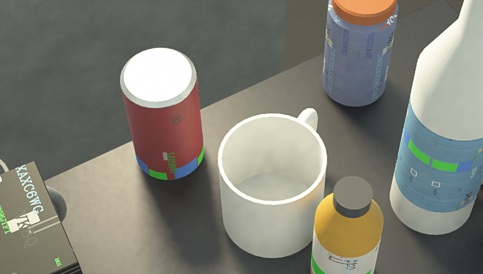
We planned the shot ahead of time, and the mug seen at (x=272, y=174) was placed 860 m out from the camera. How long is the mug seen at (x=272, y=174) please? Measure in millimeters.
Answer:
About 129 mm
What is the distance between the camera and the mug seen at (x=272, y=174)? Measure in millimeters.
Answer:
860 m can't be right. It looks like about 858 mm.
